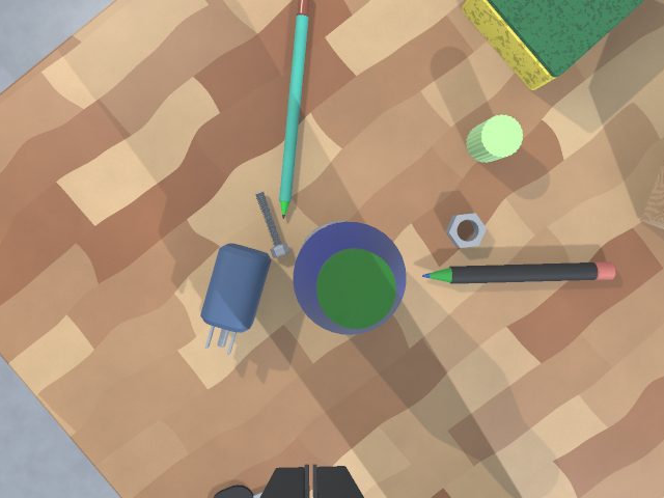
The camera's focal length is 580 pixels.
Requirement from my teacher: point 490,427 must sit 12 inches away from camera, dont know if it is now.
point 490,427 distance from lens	14.1 inches
